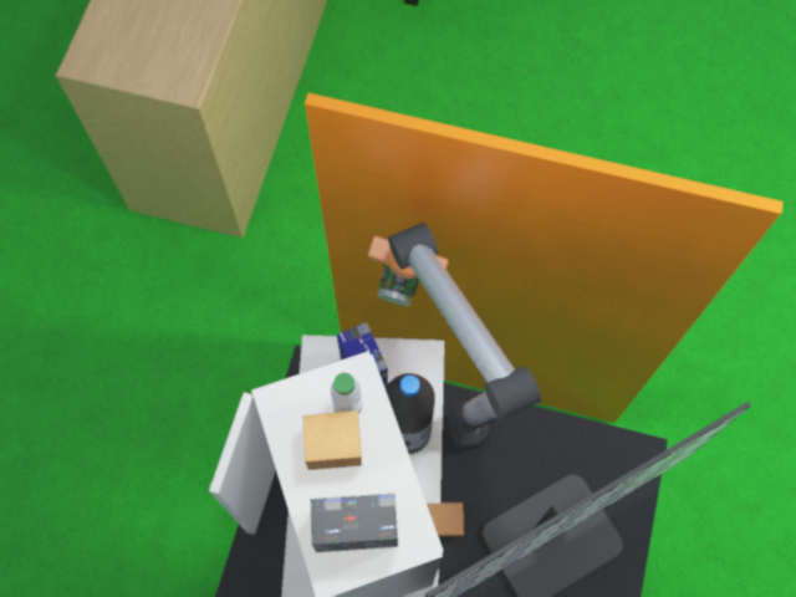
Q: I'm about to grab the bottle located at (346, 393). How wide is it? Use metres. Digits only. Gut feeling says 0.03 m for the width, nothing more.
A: 0.04
